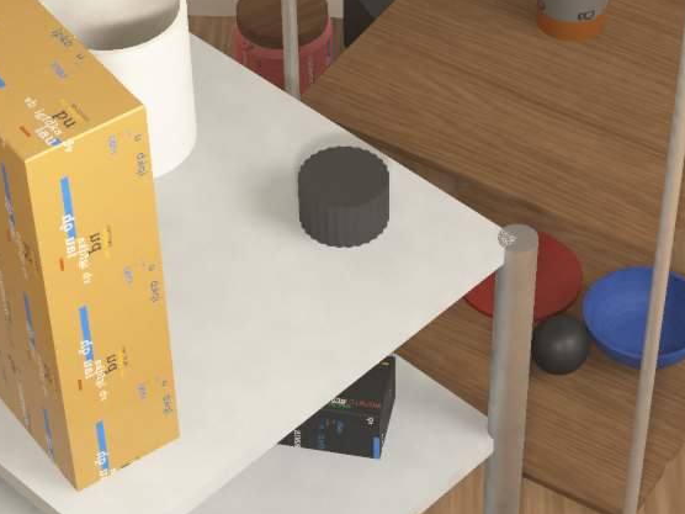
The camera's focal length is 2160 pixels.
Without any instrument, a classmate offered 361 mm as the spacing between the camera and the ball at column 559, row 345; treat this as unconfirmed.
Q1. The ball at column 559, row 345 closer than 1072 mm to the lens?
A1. Nope.

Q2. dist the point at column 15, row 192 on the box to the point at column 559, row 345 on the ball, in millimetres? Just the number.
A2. 614

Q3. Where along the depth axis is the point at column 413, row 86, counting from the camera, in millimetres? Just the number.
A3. 1290

